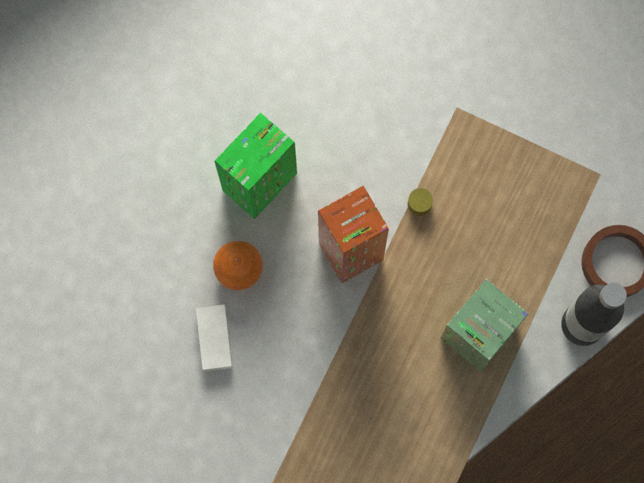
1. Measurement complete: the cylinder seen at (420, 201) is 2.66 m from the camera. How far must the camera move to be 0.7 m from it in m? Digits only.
1.96
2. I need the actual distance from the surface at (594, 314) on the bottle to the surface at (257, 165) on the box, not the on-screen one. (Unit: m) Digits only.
0.6
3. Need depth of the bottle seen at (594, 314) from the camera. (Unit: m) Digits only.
2.43
